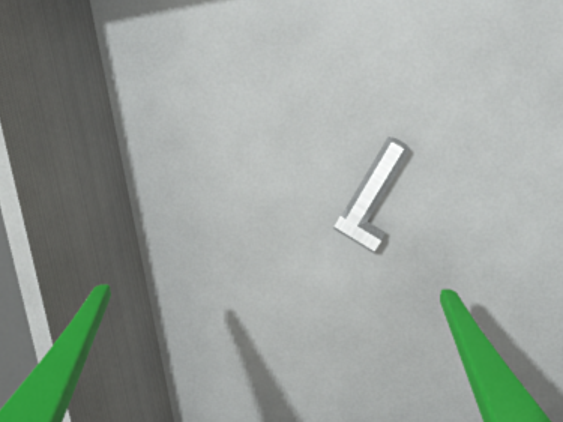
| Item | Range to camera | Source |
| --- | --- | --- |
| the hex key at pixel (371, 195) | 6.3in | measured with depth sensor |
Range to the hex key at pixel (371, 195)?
6.3in, going by the figure you gave.

